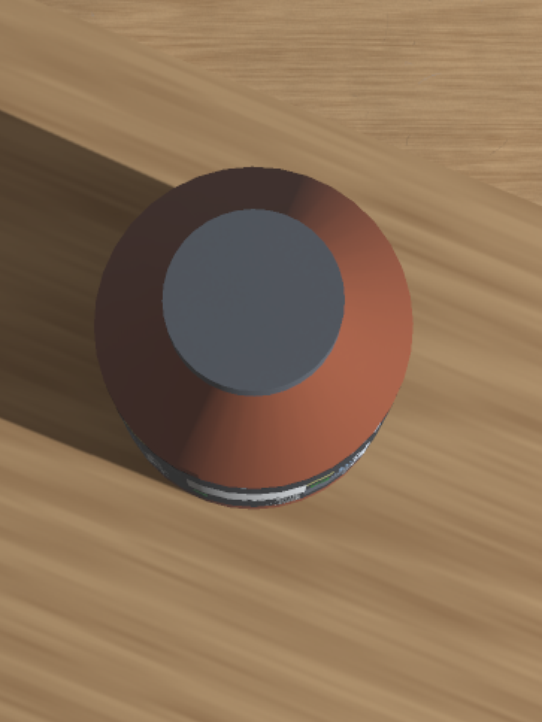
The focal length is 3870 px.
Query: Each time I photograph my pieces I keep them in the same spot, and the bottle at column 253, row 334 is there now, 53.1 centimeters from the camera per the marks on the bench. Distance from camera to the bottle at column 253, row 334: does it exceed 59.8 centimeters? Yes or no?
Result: No.
